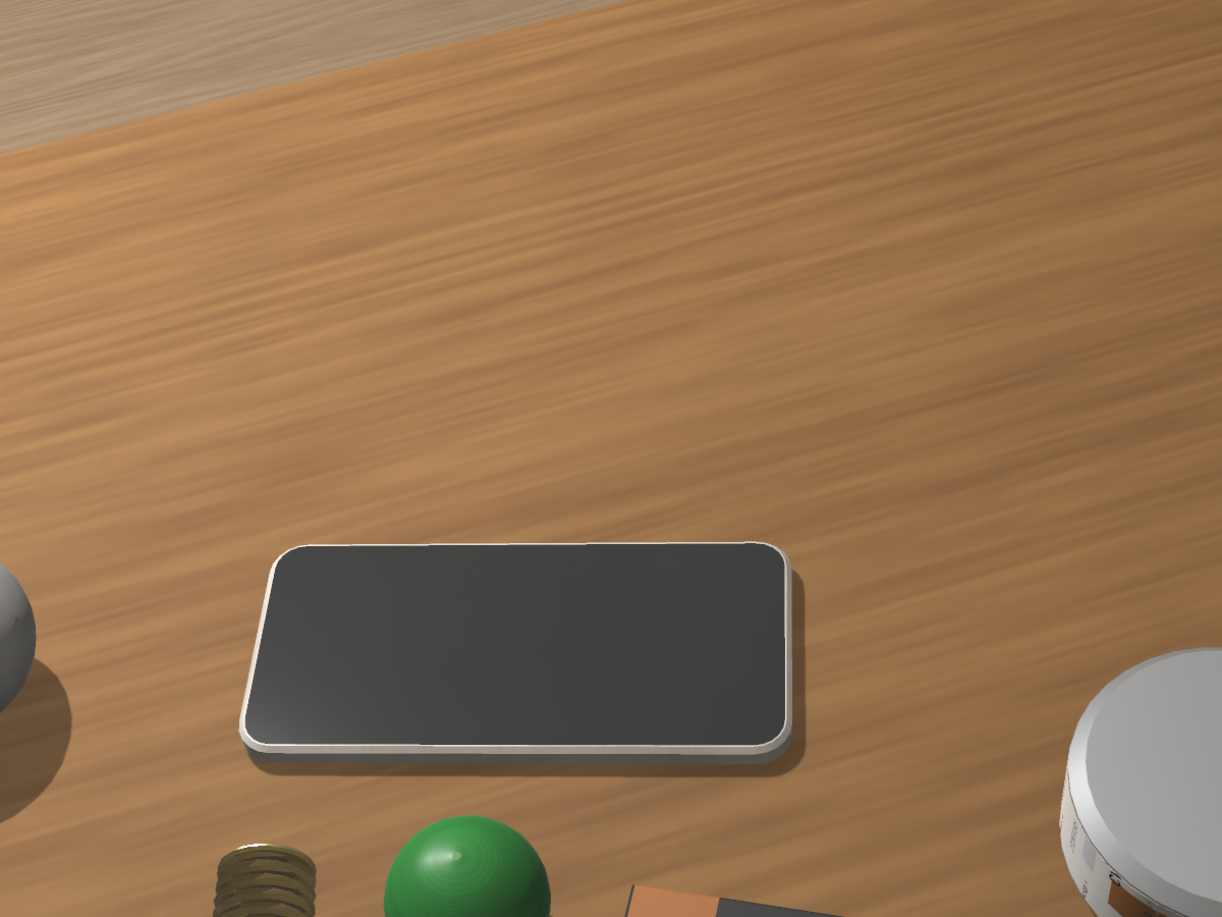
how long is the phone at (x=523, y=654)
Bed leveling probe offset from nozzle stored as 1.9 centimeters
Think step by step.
Distance from the camera ≈ 61.4 cm
Edges: (254, 653), (791, 653)
Size in the image = 791 - 254 = 537 px
Focal length ≈ 2130 px
True size = distance from the camera · size in the image / focal length = 61.4 · 537 / 2130 = 15.5 cm
